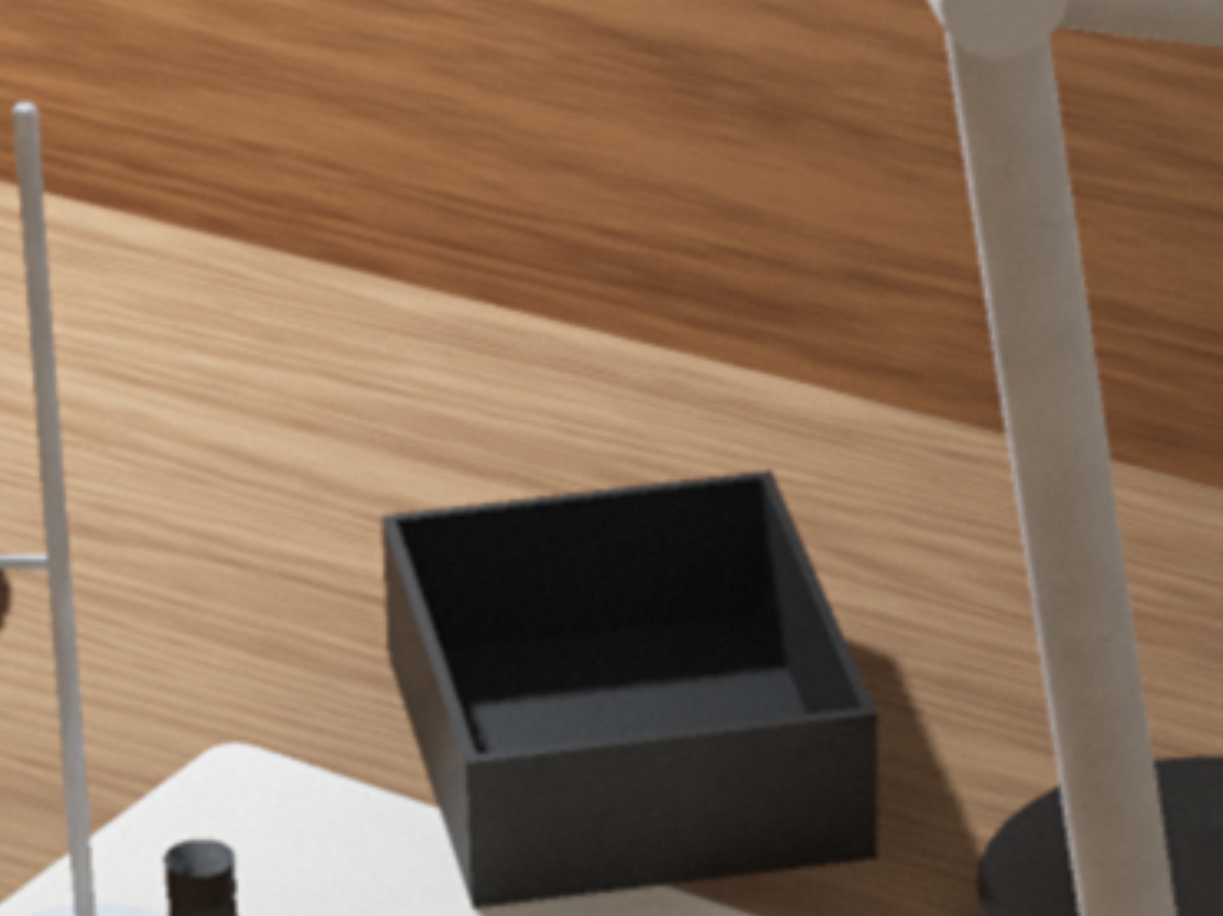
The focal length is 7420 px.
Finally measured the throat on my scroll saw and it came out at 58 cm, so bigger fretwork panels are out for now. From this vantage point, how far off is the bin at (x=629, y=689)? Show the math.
Real size ≈ 21.3 cm
Opposite edges: (408, 714), (851, 659)
Size in pixels = √((851 - 408)² + (714 - 659)²) = 446 px
Distance from the camera = focal length · real size / size in pixels = 7420 · 21.3 / 446 = 354.4 cm
